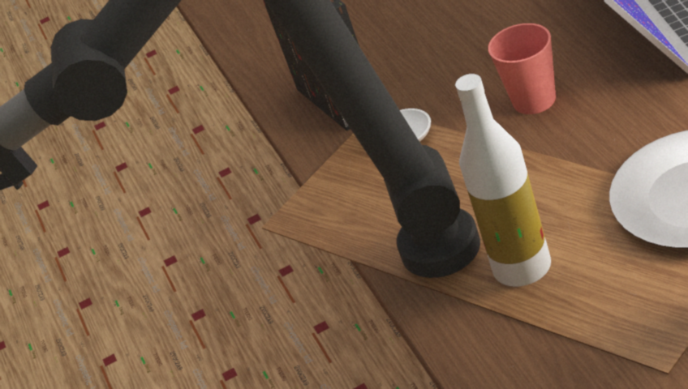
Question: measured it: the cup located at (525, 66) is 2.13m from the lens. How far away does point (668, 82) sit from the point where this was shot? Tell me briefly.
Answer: 2.17m from the camera.

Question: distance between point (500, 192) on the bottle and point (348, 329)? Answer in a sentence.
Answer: I get 1.36m.

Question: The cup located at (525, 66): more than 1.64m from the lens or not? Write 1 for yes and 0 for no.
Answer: 1

